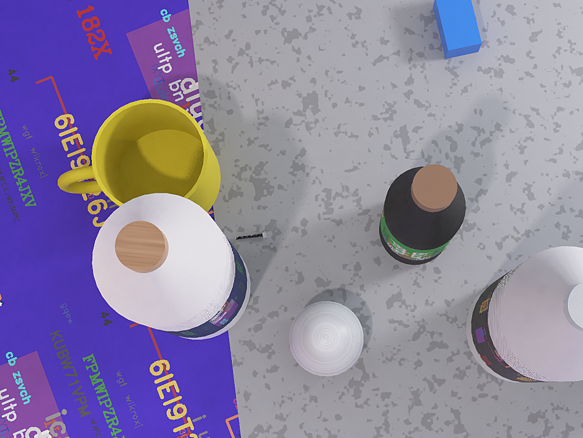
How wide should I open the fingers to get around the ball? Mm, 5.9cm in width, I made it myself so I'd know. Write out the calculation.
Real span = 5.9 cm (from the question)
No estimate is needed, so the answer is 5.9 cm.
